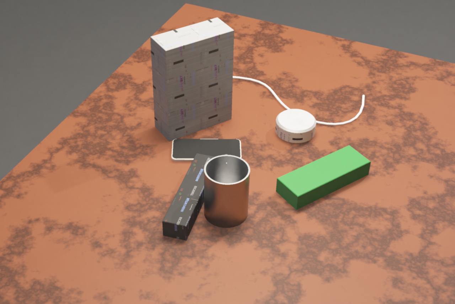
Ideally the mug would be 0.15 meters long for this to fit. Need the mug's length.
It's 0.13 meters long.

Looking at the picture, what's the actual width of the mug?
0.08 meters wide.

